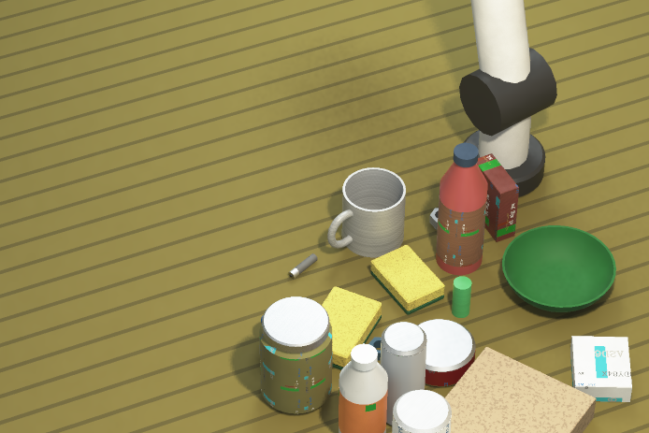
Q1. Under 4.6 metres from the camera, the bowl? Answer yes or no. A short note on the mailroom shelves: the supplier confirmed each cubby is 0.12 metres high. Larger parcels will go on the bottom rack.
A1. Yes.

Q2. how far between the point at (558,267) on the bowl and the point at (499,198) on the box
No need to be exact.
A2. 0.1 metres.

